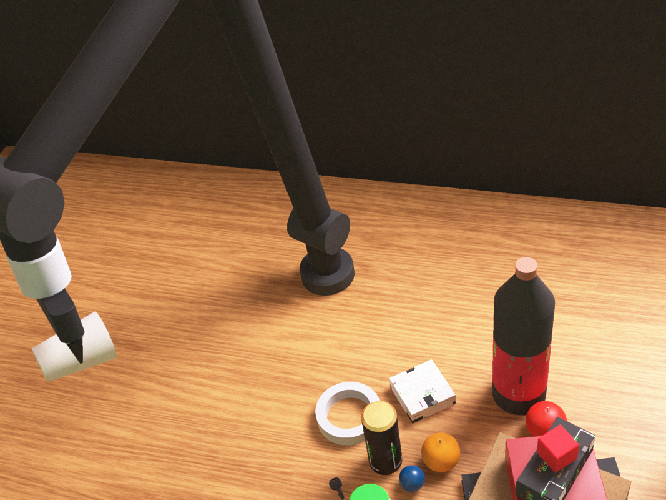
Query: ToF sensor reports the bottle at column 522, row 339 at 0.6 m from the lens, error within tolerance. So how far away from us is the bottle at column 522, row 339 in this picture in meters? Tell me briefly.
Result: 0.6 m, as you mentioned.
